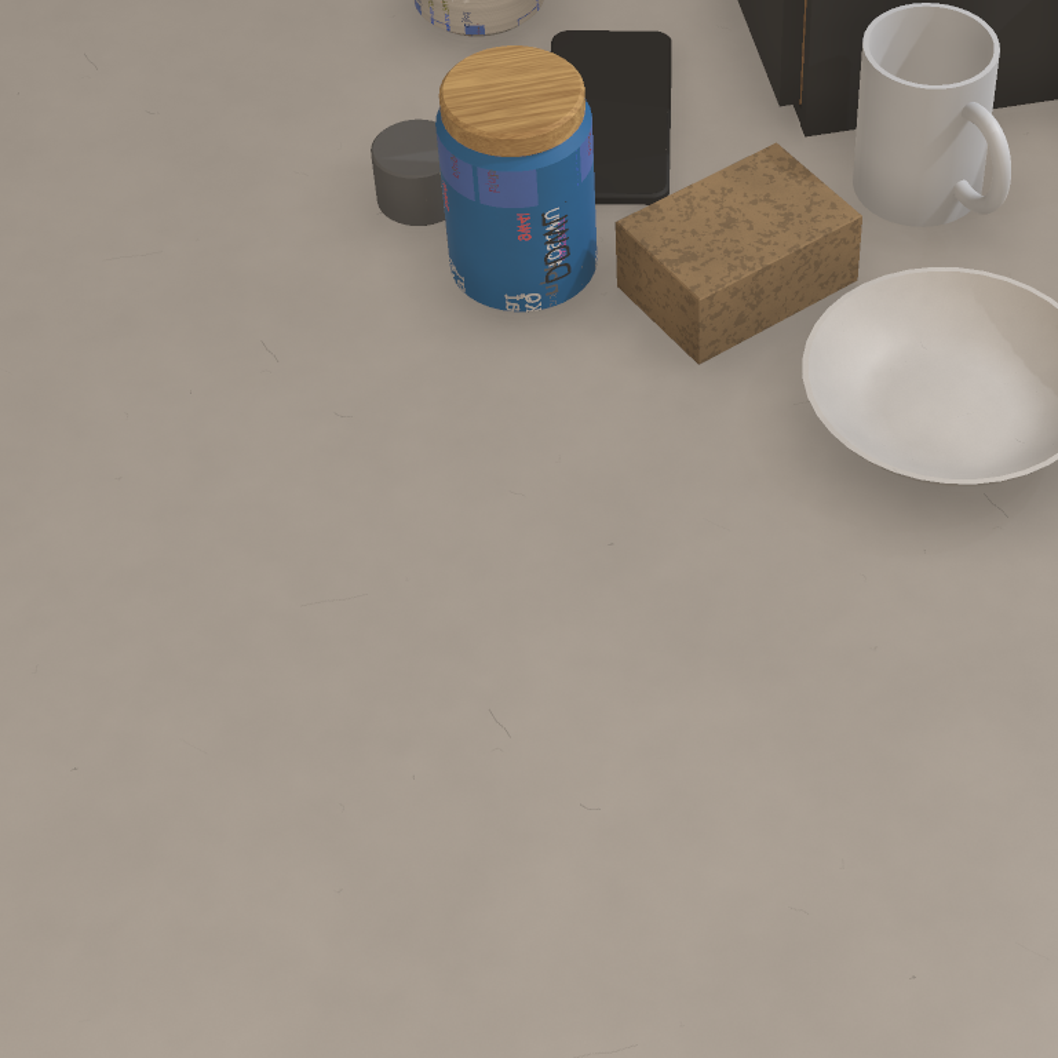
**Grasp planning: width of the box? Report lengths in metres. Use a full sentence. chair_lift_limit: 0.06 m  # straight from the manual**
The box measures 0.12 m across.

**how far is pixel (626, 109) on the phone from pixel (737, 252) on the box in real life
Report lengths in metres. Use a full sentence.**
The 3D distance between pixel (737, 252) on the box and pixel (626, 109) on the phone comes to 0.18 m.

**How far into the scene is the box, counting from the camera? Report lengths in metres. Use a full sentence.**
The distance between the lens and the box is 1.2 m.

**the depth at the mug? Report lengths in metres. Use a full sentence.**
Measured from the camera, the mug is 1.23 m away.

